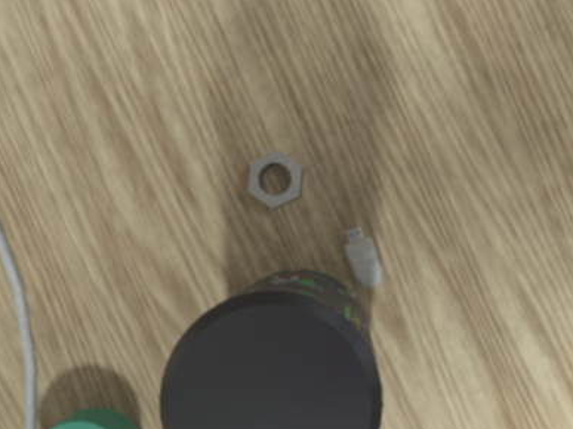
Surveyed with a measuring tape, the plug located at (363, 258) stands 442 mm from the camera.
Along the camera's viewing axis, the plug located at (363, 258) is 442 mm out.
